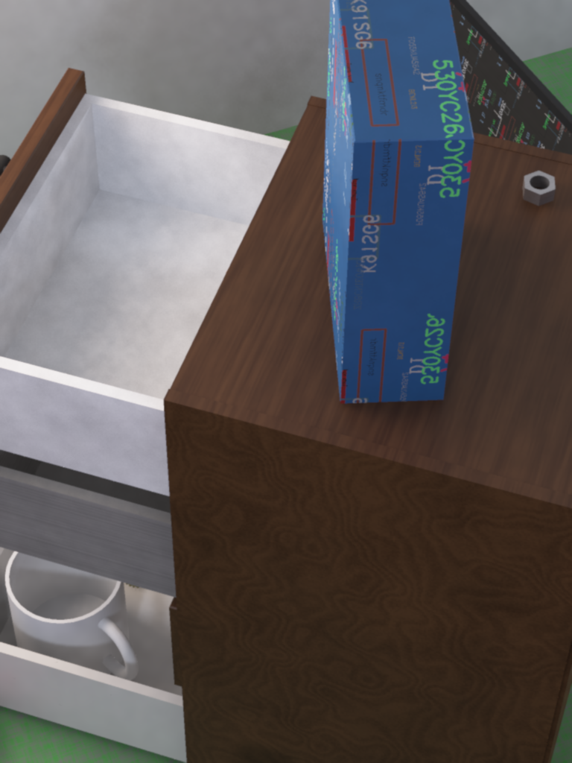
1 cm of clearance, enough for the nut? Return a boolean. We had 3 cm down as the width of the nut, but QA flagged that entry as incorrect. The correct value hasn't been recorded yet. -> False.
